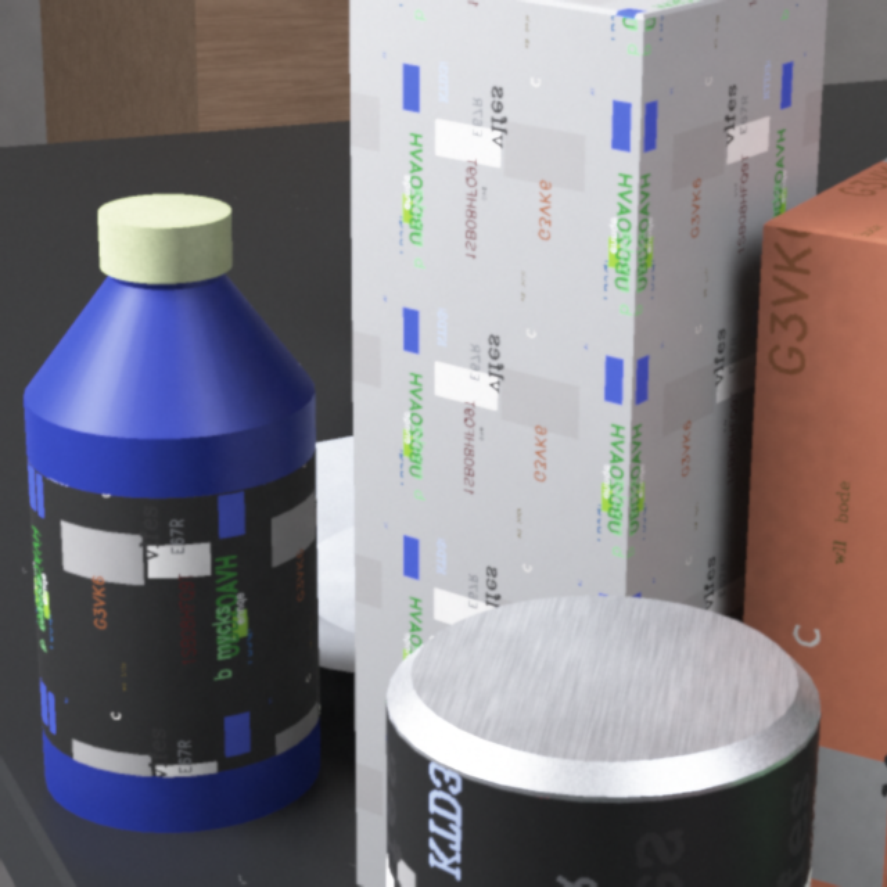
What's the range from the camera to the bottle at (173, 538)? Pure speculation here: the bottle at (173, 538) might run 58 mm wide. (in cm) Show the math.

True span ≈ 6.6 cm
Edges: (31, 520), (316, 506)
Apparent span = sqrt((316 - 31)^2 + (520 - 506)^2) = 285 px
Focal length ≈ 2480 px
Depth = focal length * true span / apparent span = 2480 * 6.6 / 285 = 57.4 cm
